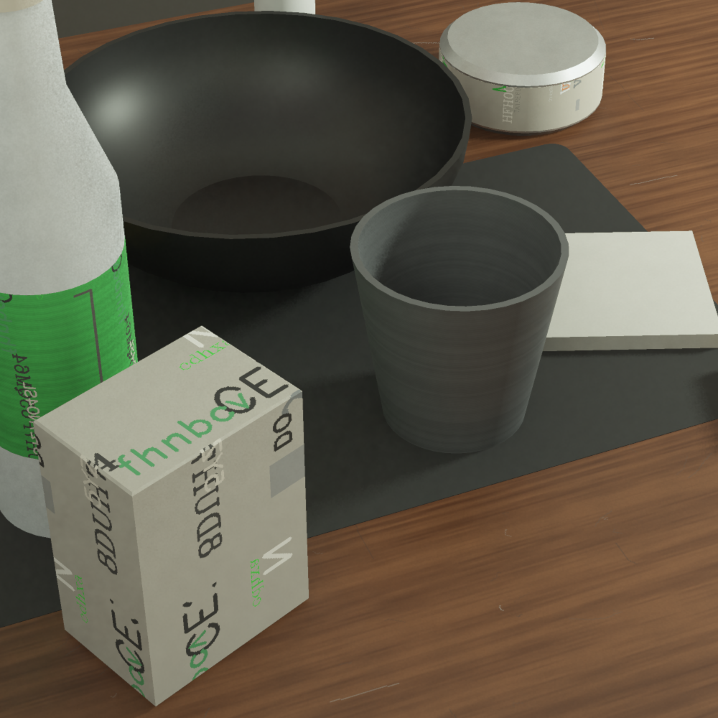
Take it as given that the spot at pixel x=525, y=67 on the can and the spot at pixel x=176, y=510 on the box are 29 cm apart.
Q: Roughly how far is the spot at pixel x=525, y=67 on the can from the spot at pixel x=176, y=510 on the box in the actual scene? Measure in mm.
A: 290
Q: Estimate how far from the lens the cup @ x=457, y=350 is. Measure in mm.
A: 496
